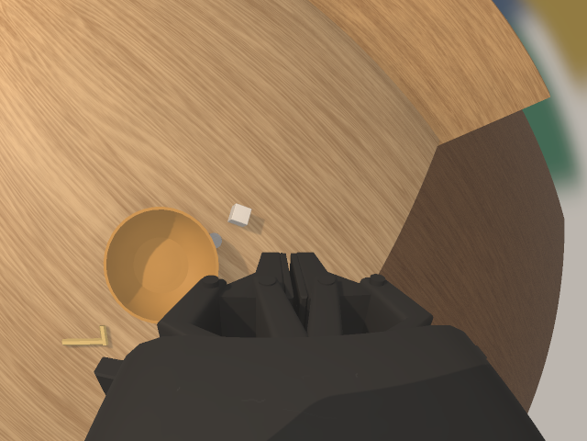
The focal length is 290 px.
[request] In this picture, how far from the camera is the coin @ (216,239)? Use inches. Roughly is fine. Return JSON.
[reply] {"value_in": 13}
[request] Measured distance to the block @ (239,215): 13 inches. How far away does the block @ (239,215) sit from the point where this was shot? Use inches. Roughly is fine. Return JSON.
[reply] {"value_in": 13}
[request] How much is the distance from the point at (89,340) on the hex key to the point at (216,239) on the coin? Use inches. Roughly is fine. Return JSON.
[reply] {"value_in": 8}
